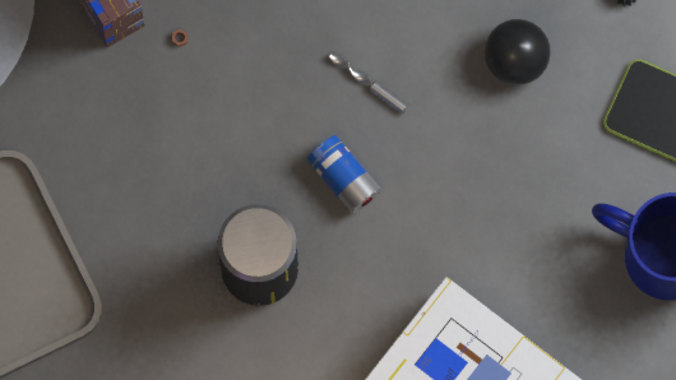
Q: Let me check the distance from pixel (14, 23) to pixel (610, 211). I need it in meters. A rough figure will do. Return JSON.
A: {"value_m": 0.5}
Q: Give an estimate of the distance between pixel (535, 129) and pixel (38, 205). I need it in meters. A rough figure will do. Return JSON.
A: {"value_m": 0.4}
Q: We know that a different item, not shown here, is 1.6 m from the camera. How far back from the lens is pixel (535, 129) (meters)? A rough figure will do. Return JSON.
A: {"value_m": 5.3}
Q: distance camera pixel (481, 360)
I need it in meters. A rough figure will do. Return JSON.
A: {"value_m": 5.2}
